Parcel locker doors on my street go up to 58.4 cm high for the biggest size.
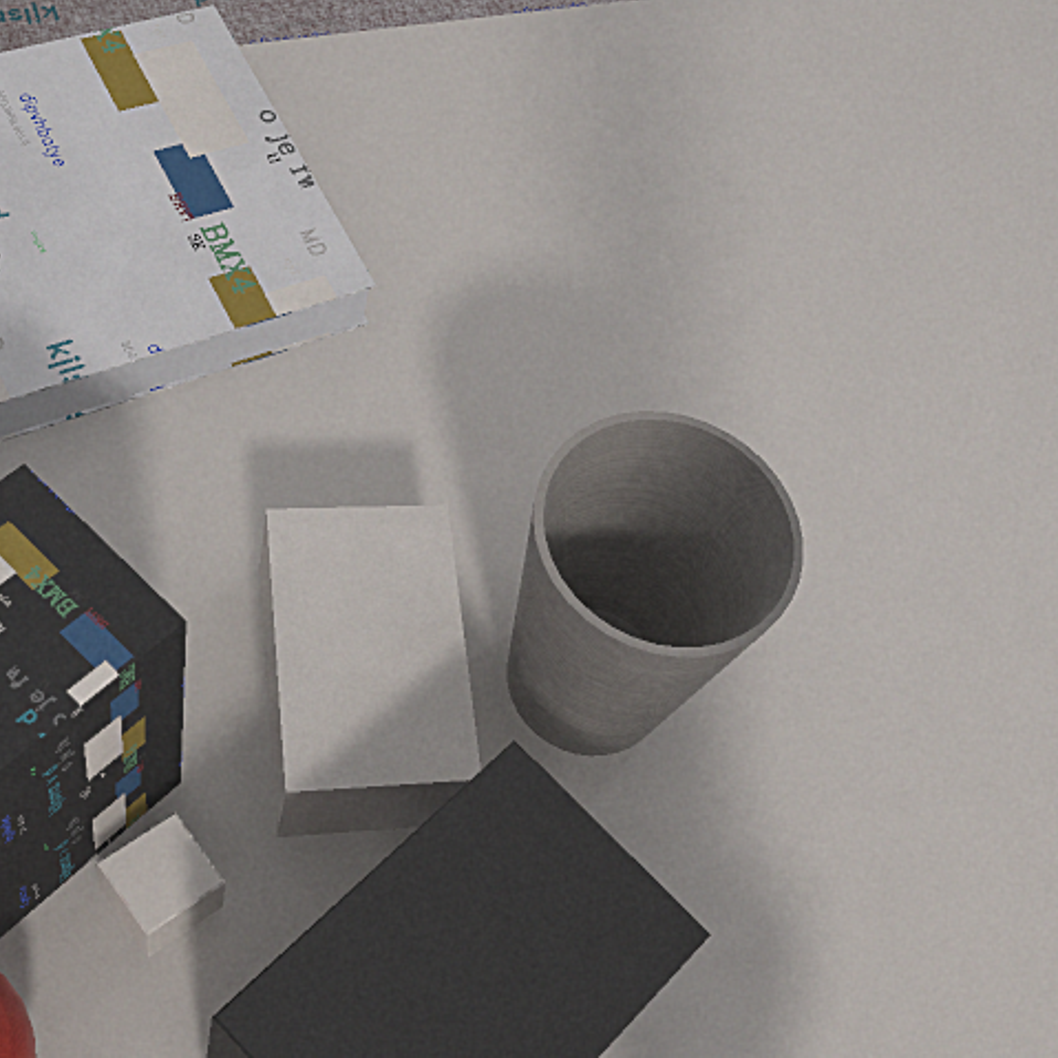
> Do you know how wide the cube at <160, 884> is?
about 3.1 cm
